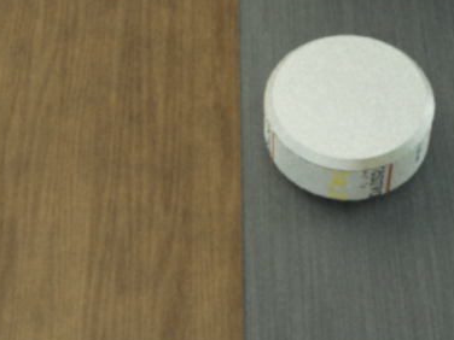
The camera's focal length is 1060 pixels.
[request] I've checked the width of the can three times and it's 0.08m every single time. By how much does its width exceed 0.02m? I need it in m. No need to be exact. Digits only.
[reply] 0.06
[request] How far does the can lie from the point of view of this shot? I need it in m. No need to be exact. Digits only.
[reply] 0.51
